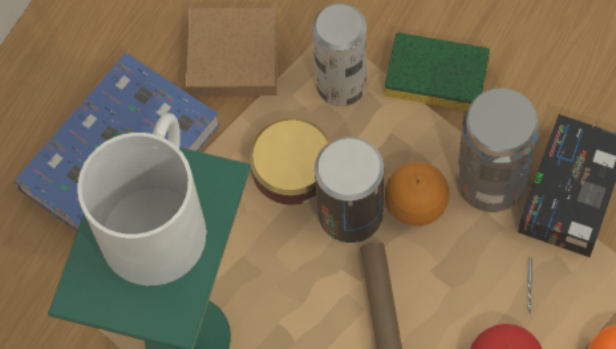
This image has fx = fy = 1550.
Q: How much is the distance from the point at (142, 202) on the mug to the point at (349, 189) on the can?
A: 0.25 metres
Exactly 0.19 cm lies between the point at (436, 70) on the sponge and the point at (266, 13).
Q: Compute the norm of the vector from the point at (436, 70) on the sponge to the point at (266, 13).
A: I think there's been a mix-up: it looks like 0.19 metres, not 0.19 cm.
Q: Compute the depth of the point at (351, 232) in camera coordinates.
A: 1.54 metres
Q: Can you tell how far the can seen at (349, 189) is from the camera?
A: 1.46 metres
